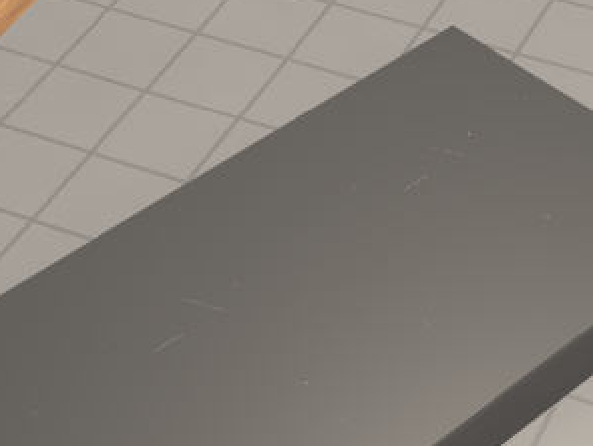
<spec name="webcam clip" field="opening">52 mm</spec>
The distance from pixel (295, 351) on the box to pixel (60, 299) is 65 mm.
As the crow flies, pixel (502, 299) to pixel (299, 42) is 151 mm.
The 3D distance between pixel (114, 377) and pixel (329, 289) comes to 62 mm.
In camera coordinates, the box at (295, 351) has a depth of 478 mm.
